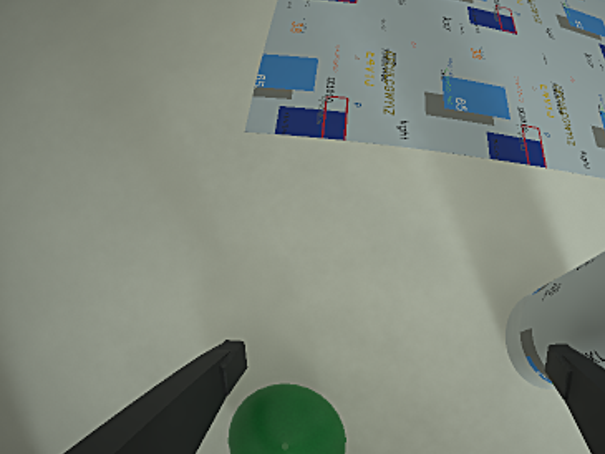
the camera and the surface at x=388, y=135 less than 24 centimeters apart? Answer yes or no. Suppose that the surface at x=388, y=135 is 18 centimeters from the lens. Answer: Yes.
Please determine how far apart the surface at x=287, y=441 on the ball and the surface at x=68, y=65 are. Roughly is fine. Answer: 20 centimeters.
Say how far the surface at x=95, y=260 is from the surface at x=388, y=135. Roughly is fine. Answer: 13 centimeters.
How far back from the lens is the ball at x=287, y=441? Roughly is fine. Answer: 10 centimeters.
